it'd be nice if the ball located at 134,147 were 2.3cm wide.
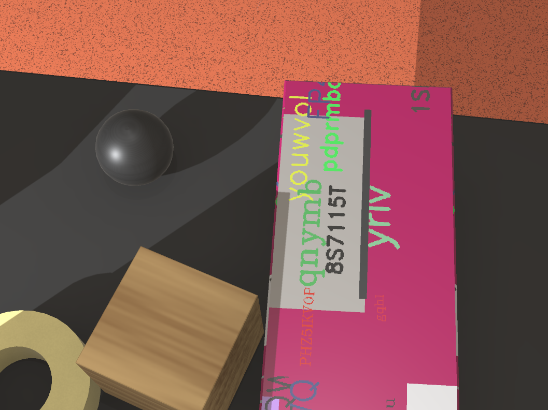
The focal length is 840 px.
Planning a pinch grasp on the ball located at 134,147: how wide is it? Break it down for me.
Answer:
Depth: about 38.0 cm
Edges: (95, 147), (173, 147)
Span in the image = 173 - 95 = 78 px
Physical span = depth * span in the image / focal length = 38.0 * 78 / 840 = 3.5 cm
